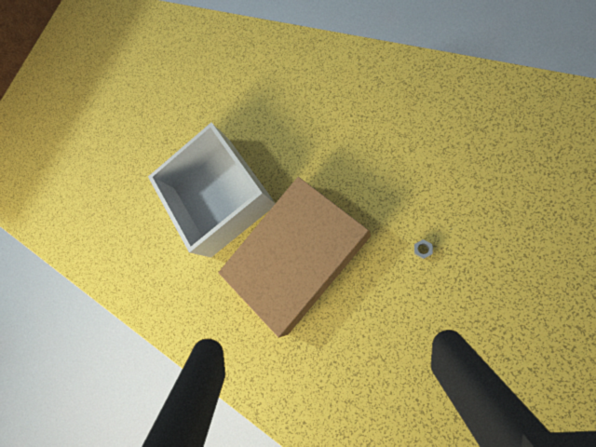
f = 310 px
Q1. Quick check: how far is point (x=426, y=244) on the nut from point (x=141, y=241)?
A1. About 16.6 inches apart.

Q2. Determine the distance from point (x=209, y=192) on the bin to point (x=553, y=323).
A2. About 17.8 inches.

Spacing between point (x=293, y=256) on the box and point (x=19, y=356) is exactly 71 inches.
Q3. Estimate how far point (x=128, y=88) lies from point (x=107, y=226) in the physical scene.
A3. I get 10.6 inches.

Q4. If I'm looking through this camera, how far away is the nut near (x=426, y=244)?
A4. It's 14.1 inches away.

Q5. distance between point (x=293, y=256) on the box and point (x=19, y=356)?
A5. I get 71 inches.

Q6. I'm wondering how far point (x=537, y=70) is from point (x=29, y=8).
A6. It comes to 38.8 inches.

